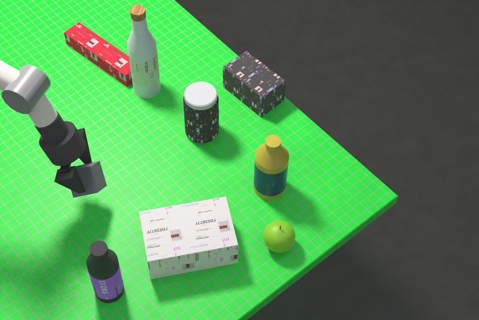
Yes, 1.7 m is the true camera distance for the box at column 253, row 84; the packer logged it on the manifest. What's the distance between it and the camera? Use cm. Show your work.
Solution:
Distance from the camera ≈ 170.0 cm (as stated)
So the depth is 170.0 cm.
